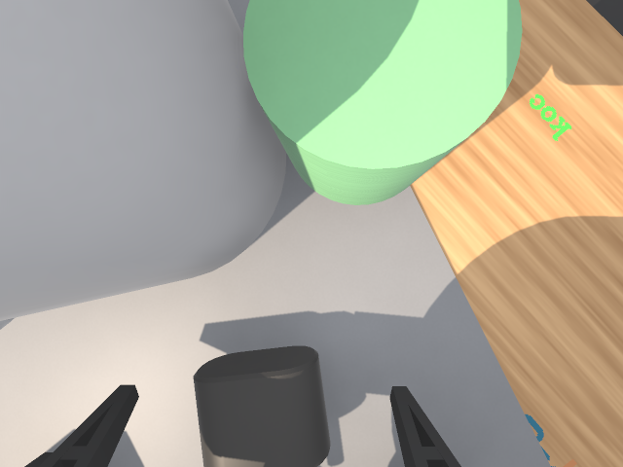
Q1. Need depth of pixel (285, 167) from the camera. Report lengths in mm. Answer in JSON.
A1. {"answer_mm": 108}

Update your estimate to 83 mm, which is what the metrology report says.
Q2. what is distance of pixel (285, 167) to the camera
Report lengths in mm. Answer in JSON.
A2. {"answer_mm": 83}

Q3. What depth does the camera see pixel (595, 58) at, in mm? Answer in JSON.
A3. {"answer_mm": 79}

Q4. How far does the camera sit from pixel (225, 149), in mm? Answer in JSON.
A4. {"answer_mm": 42}

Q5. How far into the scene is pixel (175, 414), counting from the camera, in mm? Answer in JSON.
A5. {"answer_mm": 83}

